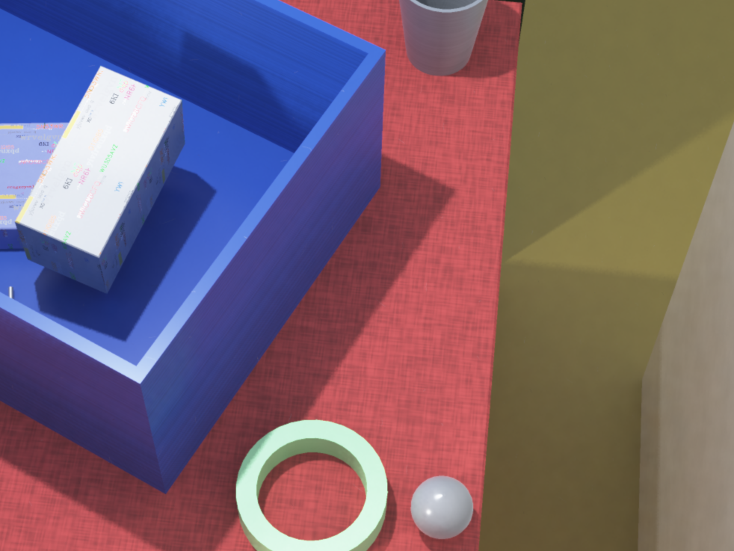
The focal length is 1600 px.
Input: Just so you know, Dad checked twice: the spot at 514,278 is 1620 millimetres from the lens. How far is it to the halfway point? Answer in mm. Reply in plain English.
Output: That comes to 810 millimetres.
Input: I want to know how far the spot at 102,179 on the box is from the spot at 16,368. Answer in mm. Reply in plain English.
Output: It comes to 118 millimetres.
